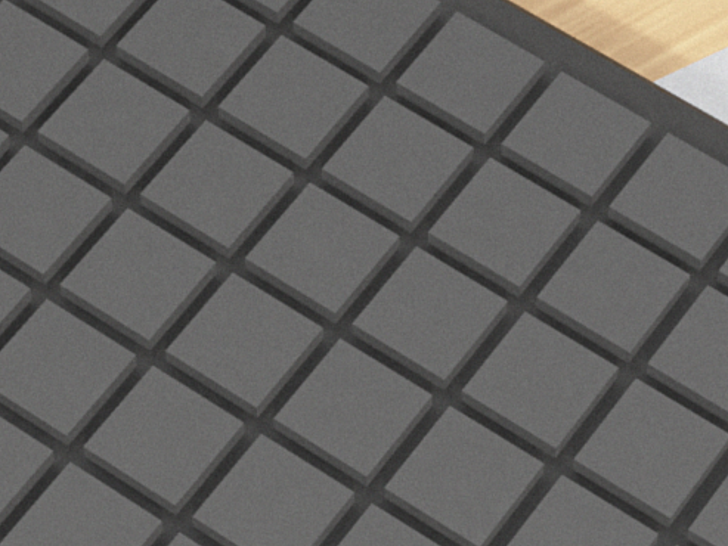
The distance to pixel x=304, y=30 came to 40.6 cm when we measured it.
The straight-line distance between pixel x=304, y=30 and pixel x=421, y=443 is 5.9 cm.
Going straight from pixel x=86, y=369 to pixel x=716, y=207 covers 7.7 cm.
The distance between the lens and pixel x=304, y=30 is 40.6 cm.
